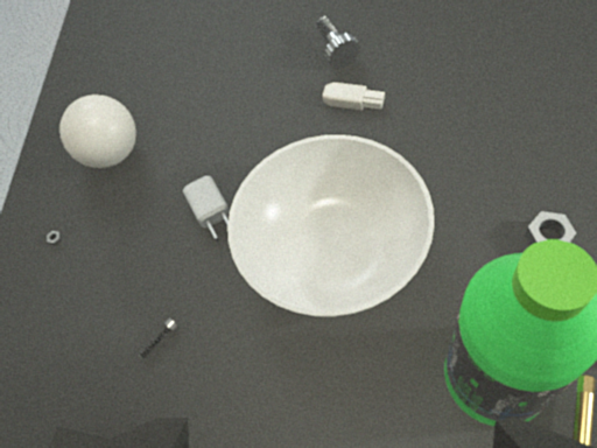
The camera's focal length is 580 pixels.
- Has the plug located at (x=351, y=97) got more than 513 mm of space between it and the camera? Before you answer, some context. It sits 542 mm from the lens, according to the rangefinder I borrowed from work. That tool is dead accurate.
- yes
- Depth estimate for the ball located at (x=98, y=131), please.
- 507 mm
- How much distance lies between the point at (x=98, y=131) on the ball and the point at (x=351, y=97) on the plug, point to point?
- 229 mm
